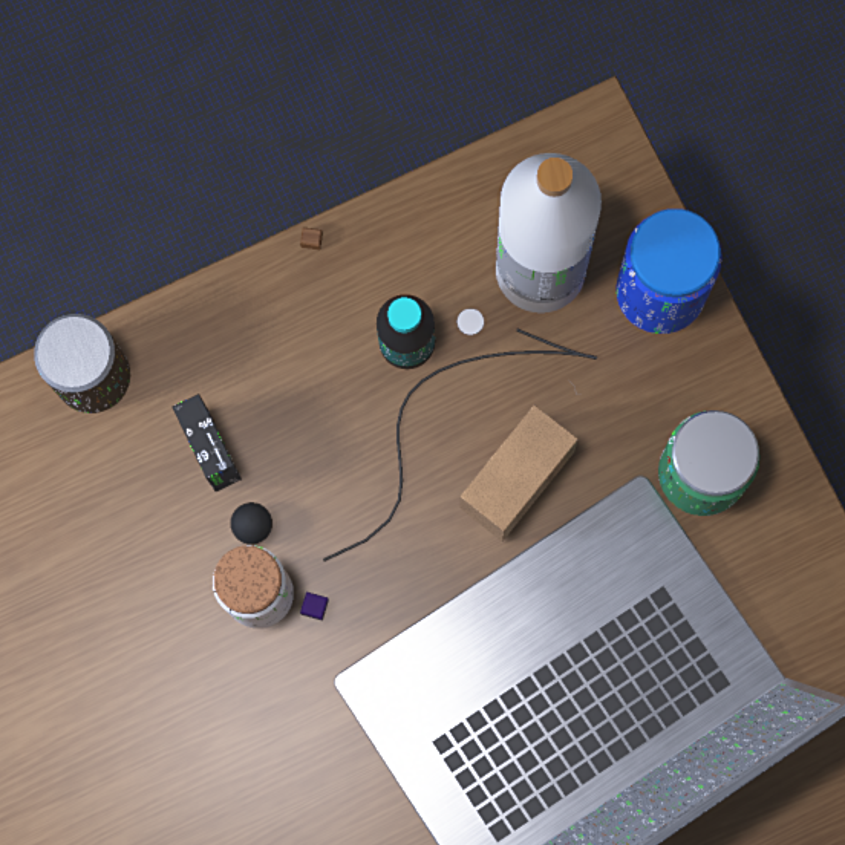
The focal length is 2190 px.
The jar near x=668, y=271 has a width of 0.08 m.
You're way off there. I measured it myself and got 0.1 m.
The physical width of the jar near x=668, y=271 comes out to 0.1 m.
